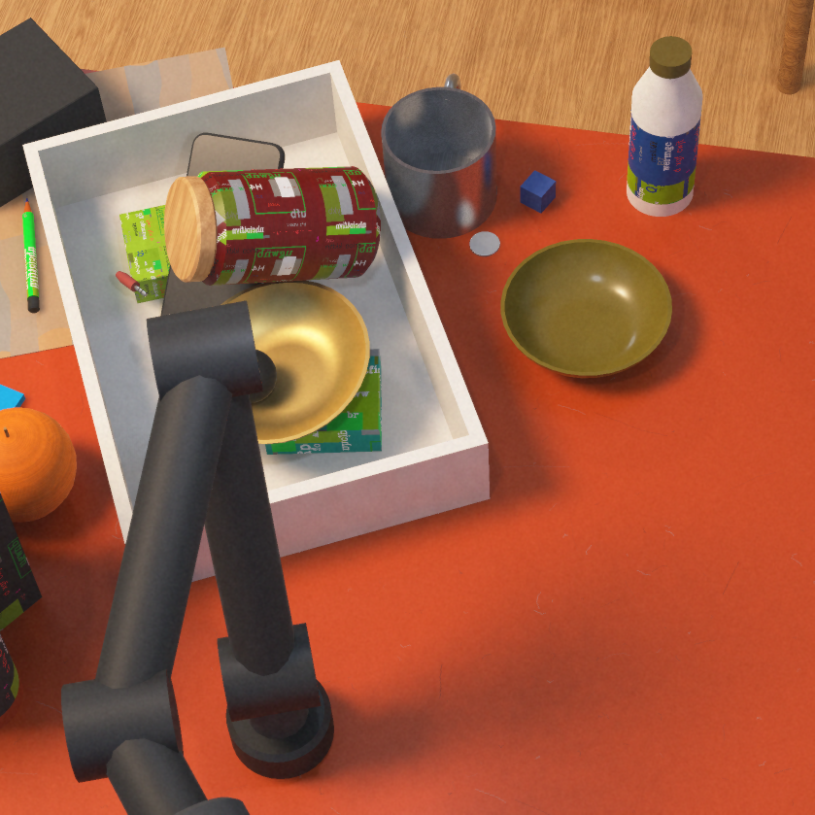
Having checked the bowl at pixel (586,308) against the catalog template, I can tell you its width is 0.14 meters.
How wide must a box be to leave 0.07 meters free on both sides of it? 0.28 meters
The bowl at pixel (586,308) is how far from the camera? 1.78 meters
